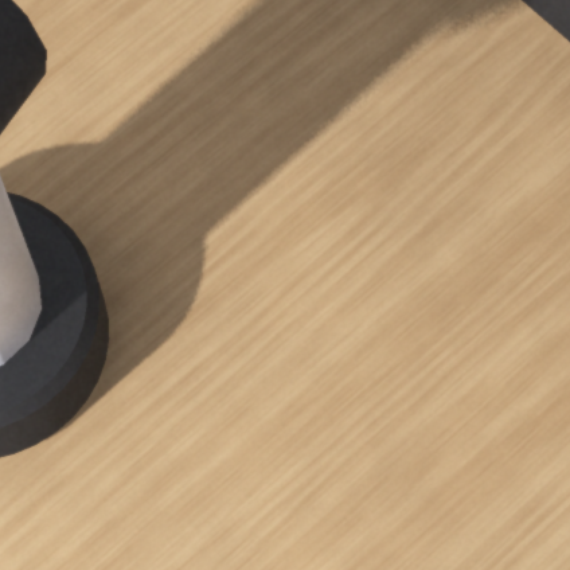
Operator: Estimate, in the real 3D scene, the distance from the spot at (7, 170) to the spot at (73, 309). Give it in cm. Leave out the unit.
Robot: 9
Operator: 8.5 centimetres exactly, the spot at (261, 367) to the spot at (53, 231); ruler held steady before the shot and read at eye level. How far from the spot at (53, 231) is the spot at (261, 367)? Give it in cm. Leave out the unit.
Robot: 8.5
